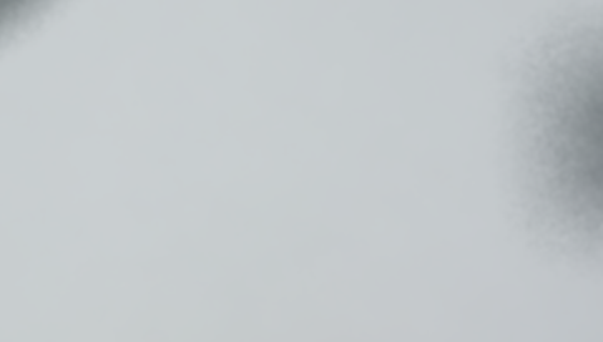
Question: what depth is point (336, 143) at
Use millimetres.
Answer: 193

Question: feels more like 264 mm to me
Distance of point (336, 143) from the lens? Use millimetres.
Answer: 193

